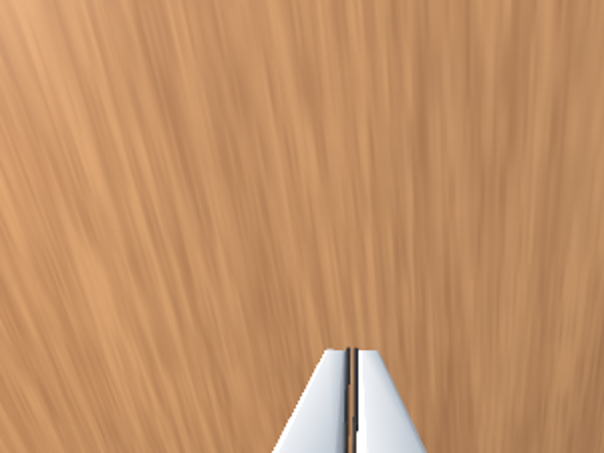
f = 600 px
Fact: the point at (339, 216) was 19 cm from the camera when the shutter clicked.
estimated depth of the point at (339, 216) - 19 cm.
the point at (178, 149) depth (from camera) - 18.6 cm.
